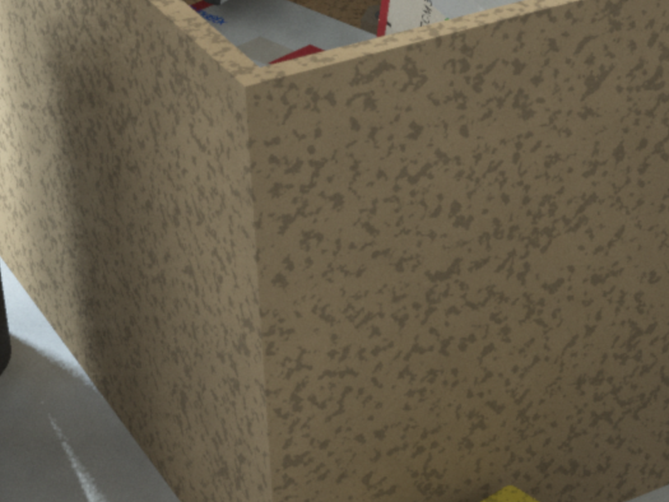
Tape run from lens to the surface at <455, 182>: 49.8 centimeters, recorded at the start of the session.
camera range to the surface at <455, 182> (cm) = 49.8
